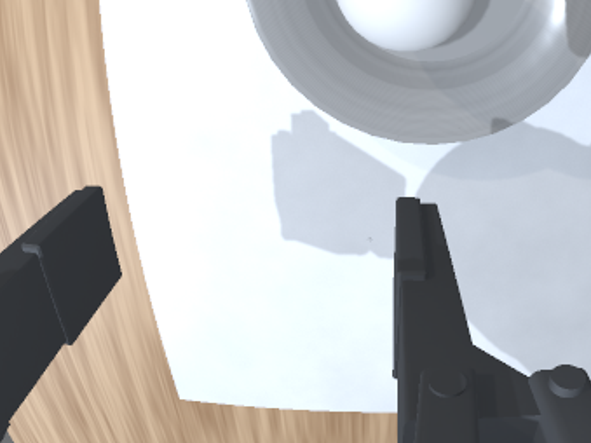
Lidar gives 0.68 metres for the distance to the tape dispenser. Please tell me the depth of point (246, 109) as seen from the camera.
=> 0.258 metres.
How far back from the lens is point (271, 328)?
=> 0.321 metres.
